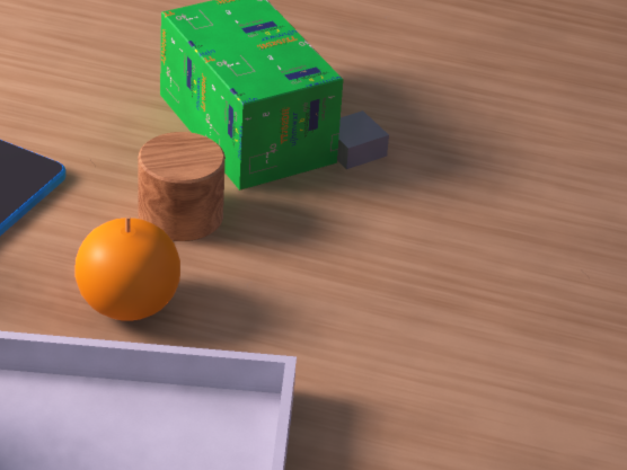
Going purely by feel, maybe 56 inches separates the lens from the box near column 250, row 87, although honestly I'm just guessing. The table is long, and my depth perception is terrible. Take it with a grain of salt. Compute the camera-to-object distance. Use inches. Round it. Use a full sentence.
The z-distance from the camera to the box near column 250, row 87 is 50 inches.
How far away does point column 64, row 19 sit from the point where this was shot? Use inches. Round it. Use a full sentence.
The range from the camera to point column 64, row 19 is 57 inches.
